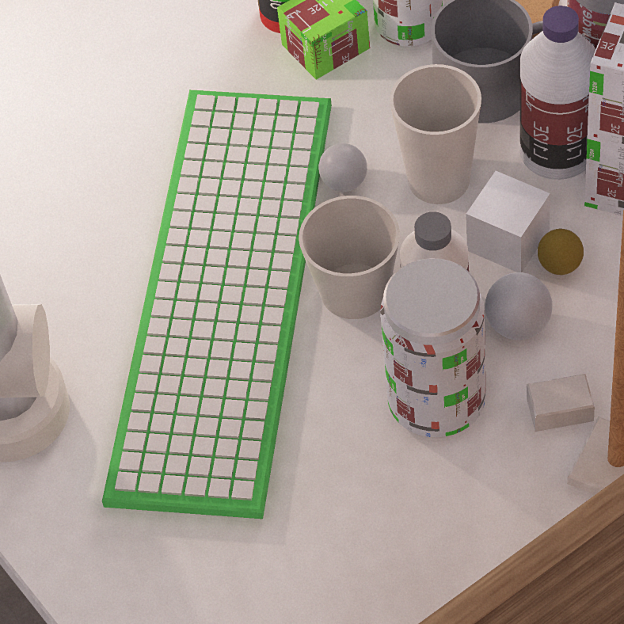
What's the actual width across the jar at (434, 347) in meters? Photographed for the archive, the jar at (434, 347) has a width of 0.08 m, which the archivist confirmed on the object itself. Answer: 0.08
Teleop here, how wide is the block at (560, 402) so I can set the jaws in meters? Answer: 0.05
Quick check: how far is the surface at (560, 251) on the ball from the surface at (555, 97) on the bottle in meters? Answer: 0.13
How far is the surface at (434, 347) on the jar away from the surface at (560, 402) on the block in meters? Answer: 0.15
